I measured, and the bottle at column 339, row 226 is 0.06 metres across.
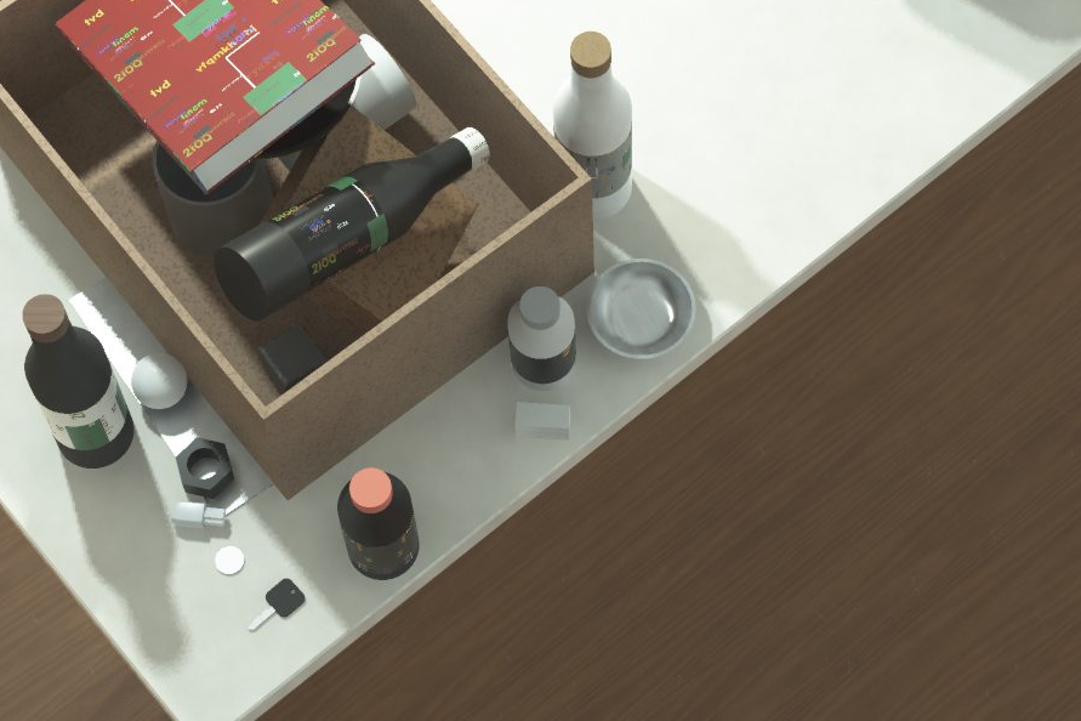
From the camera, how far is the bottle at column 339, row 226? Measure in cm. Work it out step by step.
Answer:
Actual span ~ 6.0 cm (from the question)
Opposite edges: (334, 182), (375, 251)
Span in pixels = sqrt((375 - 334)**2 + (251 - 182)**2) = 80 px
Focal length ~ 3090 px
Distance = focal length * actual span / span in pixels = 3090 * 6.0 / 80 = 231.8 cm
